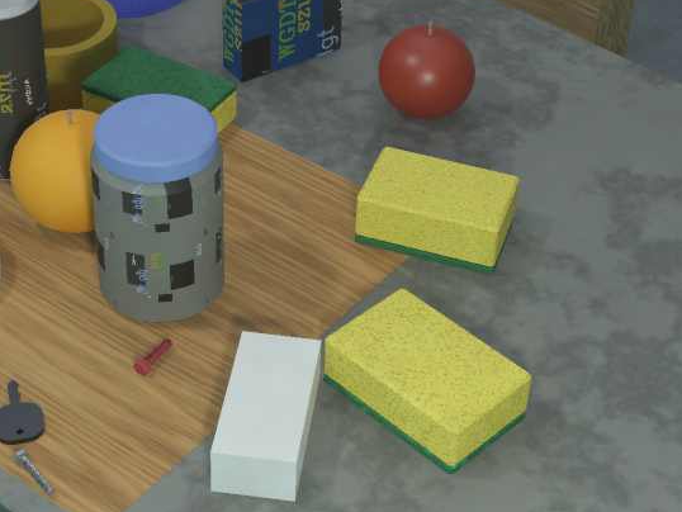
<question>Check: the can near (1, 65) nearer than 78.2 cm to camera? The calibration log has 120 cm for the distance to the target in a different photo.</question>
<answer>No</answer>
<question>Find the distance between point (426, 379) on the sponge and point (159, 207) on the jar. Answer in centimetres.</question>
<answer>Roughly 18 cm</answer>
